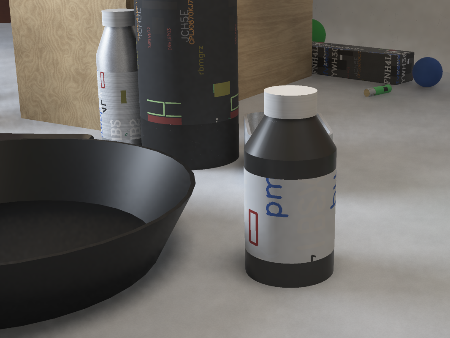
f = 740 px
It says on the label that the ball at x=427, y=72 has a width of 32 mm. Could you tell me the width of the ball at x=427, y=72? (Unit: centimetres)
3.2 cm
